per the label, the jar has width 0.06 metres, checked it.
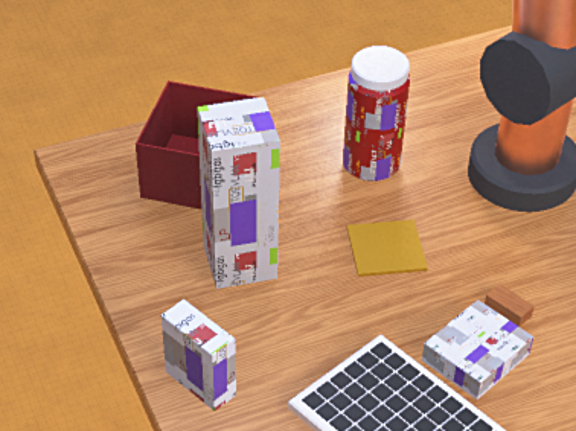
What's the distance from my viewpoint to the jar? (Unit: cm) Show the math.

True span = 6.0 cm (from the question)
Endpoints: (347, 111), (405, 115)
Span in pixels = sqrt((405 - 347)**2 + (115 - 111)**2) = 58 px
Focal length ~ 1280 px
Distance from the camera = focal length * true span / span in pixels = 1280 * 6.0 / 58 = 132.4 cm
